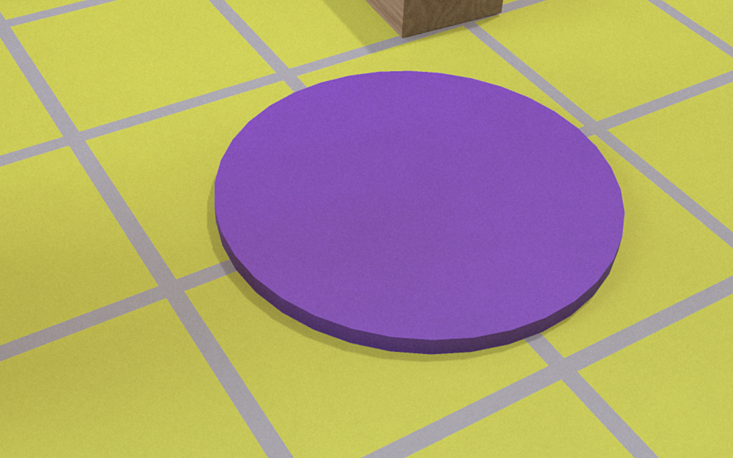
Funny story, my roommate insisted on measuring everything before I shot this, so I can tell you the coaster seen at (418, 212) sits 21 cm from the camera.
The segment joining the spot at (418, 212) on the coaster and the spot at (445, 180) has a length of 1.2 cm.
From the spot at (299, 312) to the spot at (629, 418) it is 6.1 cm.
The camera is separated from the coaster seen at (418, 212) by 21 cm.
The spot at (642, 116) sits 24.4 cm from the camera.
